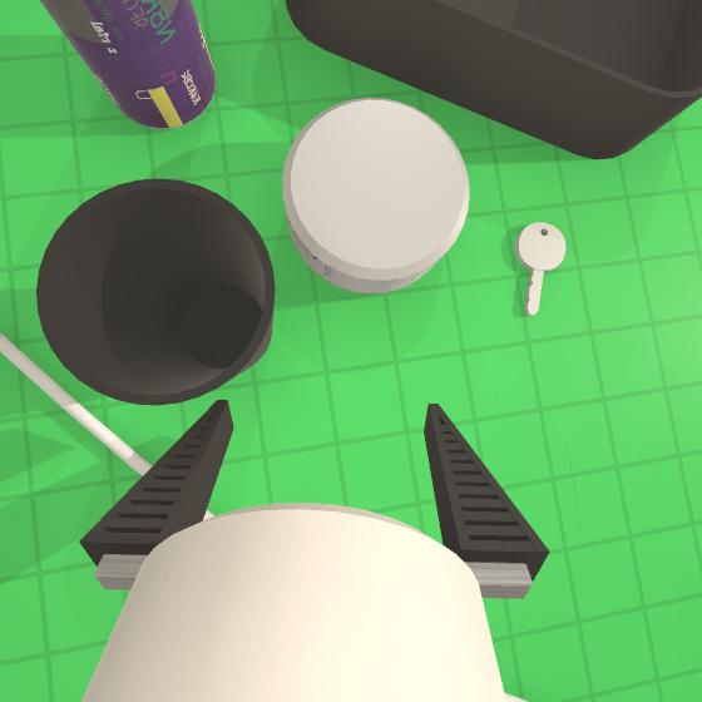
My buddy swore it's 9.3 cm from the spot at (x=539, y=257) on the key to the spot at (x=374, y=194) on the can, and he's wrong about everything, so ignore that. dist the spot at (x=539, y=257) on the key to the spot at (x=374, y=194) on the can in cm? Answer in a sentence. Going straight from the spot at (x=539, y=257) on the key to the spot at (x=374, y=194) on the can covers 9.9 cm.
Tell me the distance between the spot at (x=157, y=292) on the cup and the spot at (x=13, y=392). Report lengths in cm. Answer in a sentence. Taking depth into account, the spot at (x=157, y=292) on the cup and the spot at (x=13, y=392) are 9.2 cm apart.
